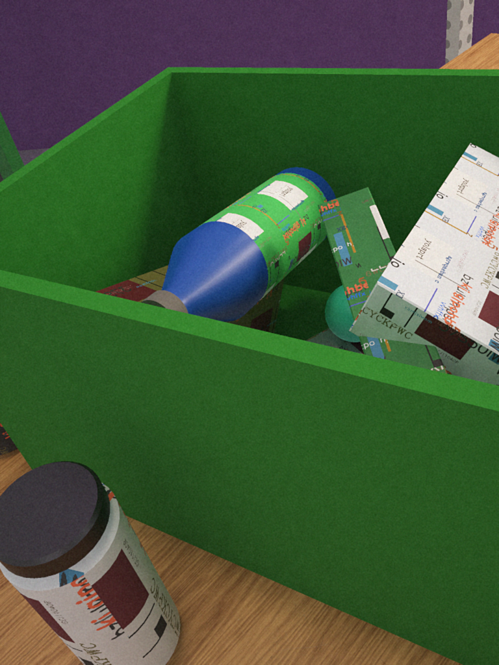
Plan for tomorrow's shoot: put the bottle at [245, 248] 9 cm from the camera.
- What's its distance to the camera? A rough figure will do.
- Approx. 39 cm.
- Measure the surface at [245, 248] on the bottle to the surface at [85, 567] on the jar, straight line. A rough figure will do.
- Approx. 21 cm.
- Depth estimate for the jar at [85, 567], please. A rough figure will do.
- Approx. 29 cm.
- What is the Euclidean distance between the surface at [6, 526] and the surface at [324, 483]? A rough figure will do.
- Approx. 15 cm.
